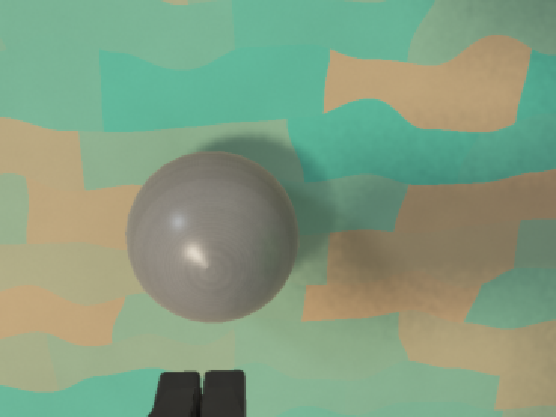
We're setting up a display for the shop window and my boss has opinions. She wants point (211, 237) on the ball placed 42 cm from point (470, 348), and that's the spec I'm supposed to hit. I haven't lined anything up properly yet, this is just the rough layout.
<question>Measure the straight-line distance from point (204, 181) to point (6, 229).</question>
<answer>Approximately 9.3 cm</answer>
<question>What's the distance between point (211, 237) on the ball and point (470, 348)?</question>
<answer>Approximately 14 cm</answer>
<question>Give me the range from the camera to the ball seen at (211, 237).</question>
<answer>Approximately 17.1 cm</answer>
